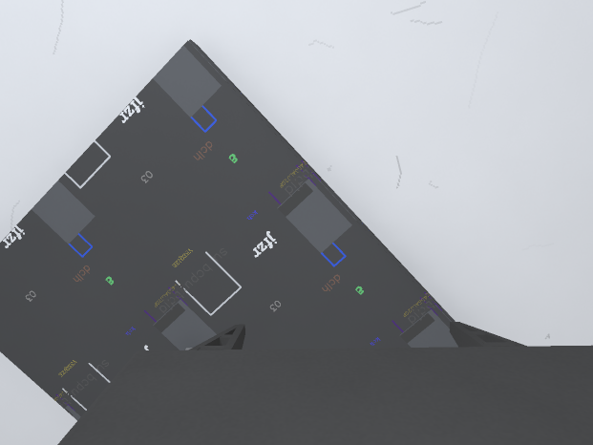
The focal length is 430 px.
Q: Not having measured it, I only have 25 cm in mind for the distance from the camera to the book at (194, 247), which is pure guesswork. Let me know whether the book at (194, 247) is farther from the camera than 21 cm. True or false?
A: False
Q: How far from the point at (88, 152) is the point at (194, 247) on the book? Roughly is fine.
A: 6 cm
